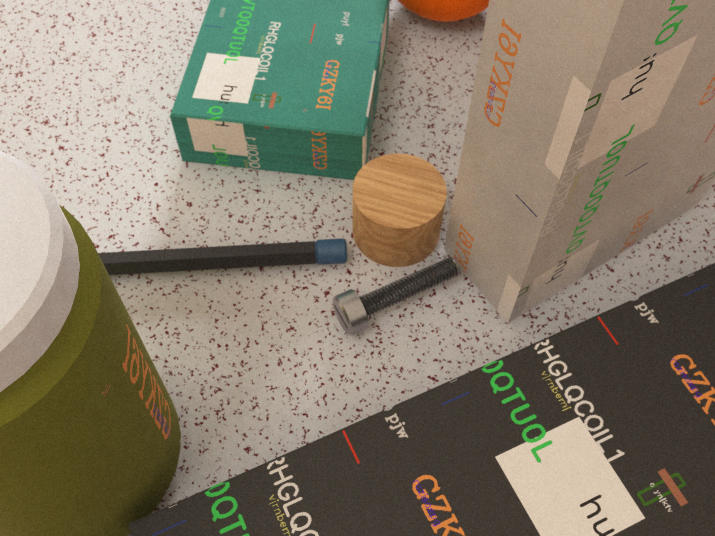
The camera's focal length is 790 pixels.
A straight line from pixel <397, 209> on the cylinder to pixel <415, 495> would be 10.1 centimeters long.
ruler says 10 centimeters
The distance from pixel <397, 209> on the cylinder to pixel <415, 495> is 10 centimeters.
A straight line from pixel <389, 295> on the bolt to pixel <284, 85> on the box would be 9.3 centimeters long.
